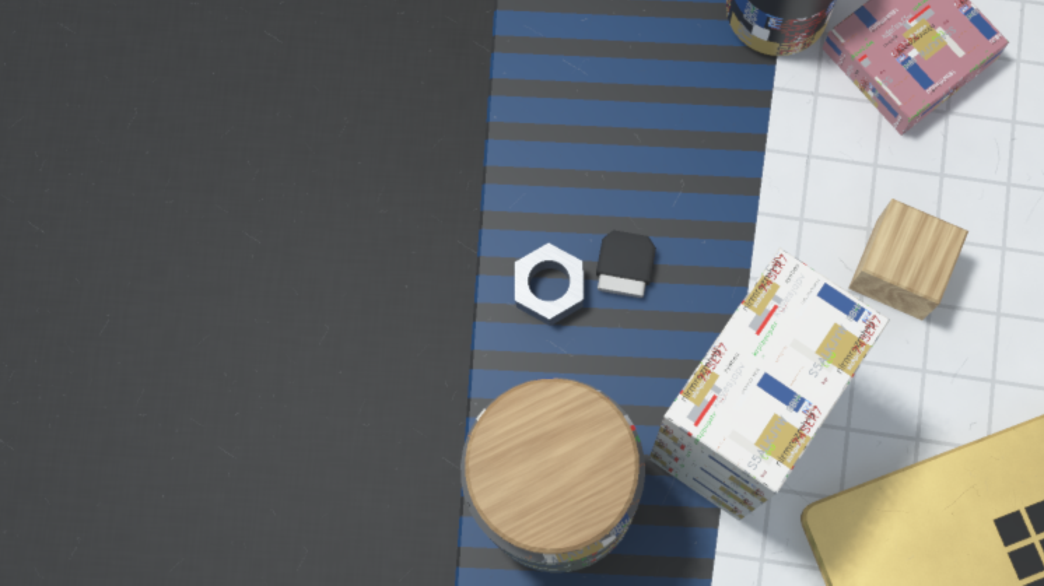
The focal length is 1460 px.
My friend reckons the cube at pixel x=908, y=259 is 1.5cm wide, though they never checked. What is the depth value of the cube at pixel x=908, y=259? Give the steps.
True size ≈ 4.8 cm
Edges: (868, 243), (949, 277)
Apparent size = √((949 - 868)² + (277 - 243)²) = 88 px
Depth = focal length × true size / apparent size = 1460 × 4.8 / 88 = 79.6 cm
